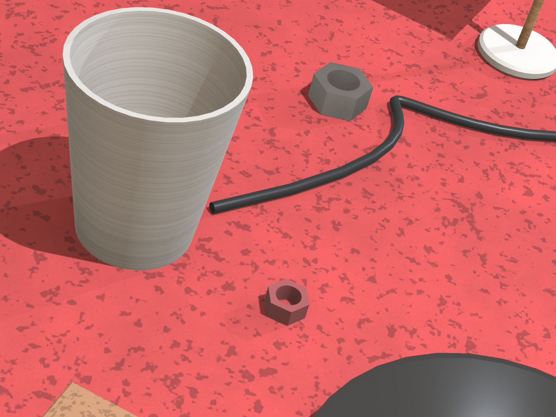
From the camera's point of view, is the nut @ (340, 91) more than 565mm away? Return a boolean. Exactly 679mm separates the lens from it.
true

